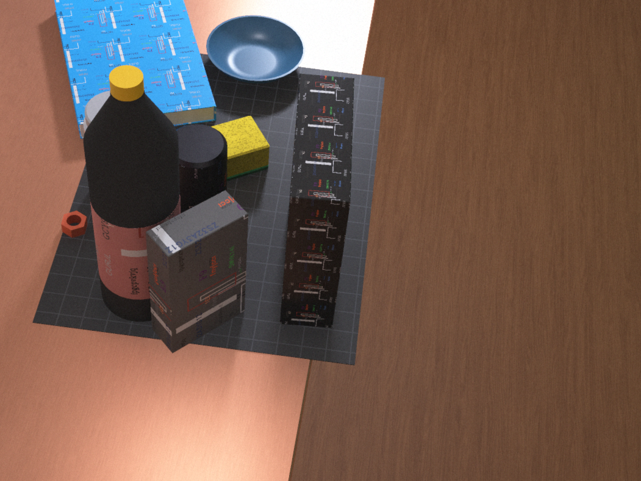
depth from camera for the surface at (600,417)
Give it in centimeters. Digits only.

200

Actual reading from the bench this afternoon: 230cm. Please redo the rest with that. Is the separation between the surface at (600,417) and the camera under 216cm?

no

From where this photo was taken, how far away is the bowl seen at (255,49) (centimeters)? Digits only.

172

